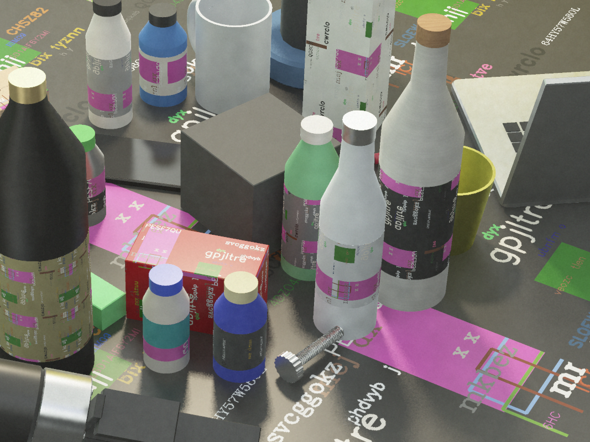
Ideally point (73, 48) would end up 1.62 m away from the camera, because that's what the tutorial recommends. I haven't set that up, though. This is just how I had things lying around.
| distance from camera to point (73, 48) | 2 m |
